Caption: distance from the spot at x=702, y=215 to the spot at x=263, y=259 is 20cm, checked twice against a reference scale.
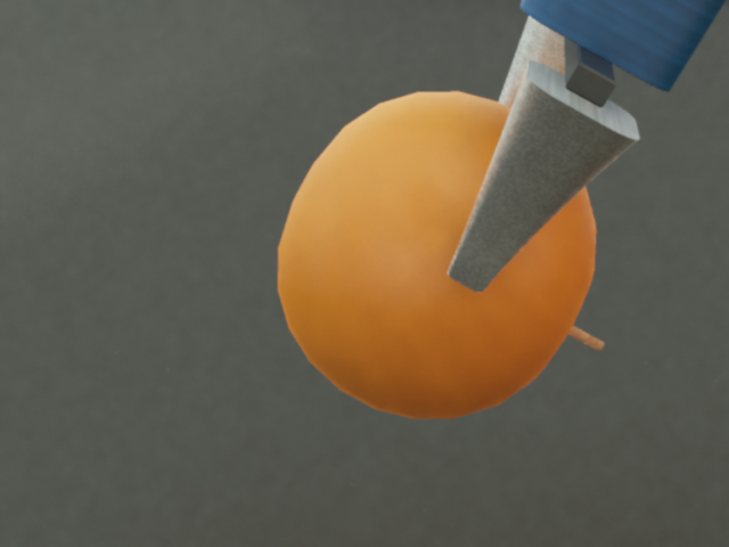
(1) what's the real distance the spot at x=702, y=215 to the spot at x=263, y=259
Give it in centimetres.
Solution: It comes to 20cm.
